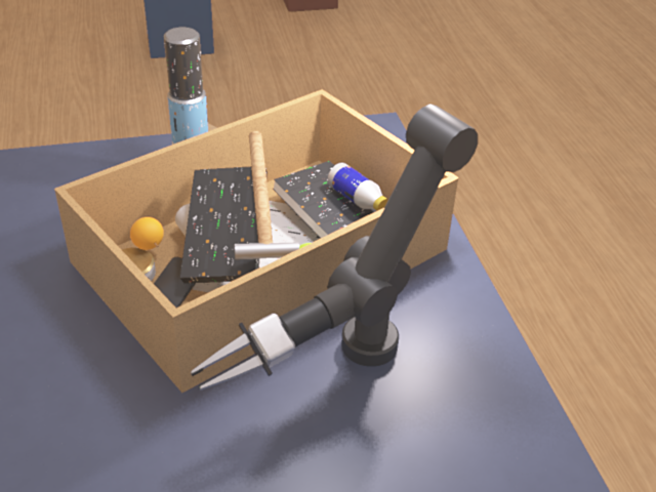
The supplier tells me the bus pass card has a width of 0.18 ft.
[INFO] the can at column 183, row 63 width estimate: 0.2 ft
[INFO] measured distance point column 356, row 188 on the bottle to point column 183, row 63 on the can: 1.3 ft
